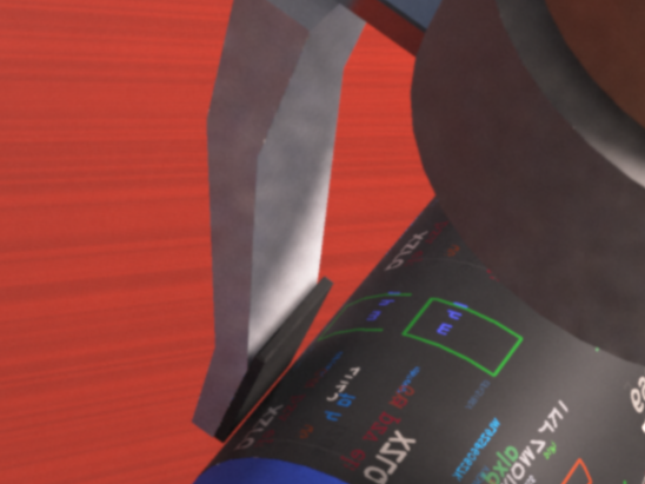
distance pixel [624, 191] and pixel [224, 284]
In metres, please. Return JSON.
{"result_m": 0.11}
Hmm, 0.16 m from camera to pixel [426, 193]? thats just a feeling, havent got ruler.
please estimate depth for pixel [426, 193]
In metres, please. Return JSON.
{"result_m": 0.85}
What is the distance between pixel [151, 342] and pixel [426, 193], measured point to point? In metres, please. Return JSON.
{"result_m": 0.18}
